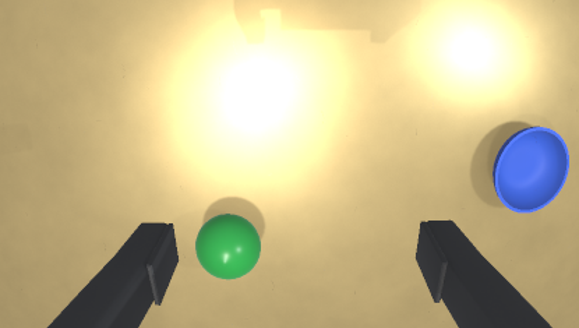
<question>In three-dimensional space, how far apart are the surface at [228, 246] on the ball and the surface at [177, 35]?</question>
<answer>169 millimeters</answer>
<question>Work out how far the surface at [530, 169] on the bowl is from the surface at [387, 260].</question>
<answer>163 millimeters</answer>
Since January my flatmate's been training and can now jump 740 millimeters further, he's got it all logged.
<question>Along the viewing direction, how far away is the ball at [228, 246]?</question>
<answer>323 millimeters</answer>
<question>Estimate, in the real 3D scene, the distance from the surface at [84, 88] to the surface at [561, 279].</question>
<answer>525 millimeters</answer>
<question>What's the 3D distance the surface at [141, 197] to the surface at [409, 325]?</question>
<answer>299 millimeters</answer>
